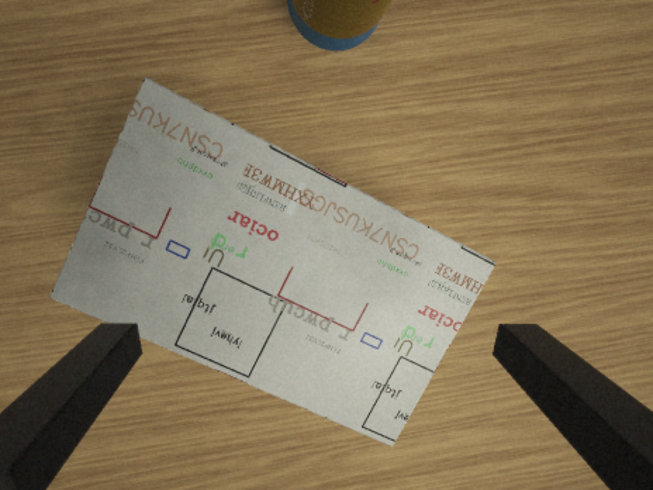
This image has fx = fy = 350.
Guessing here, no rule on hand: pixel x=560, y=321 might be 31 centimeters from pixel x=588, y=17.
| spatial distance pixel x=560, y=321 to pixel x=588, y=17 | 19 centimeters |
